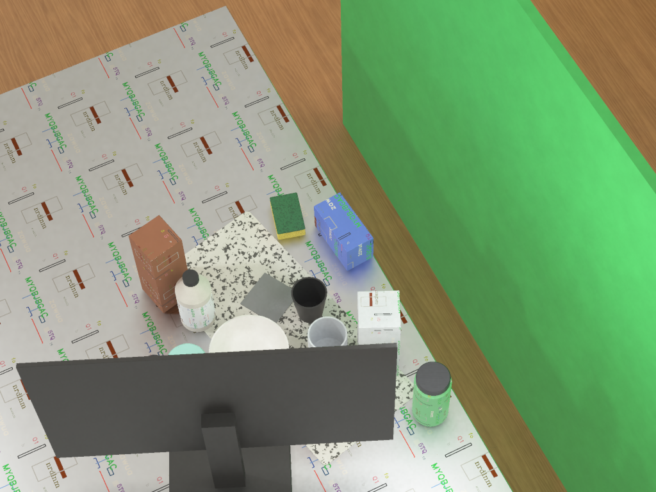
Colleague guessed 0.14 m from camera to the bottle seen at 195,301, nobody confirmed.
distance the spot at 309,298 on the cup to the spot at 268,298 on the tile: 0.08 m
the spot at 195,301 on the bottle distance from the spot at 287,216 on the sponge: 0.3 m
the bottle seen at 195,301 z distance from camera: 2.79 m
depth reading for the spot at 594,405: 2.99 m
